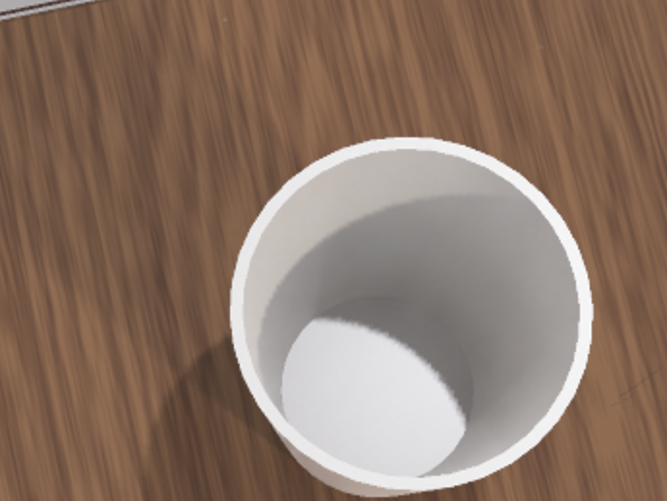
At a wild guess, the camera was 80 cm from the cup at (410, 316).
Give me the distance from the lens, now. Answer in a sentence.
The range from the camera to the cup at (410, 316) is 62.8 cm.
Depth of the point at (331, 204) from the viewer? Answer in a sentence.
Along the camera's viewing axis, the point at (331, 204) is 55.4 cm out.
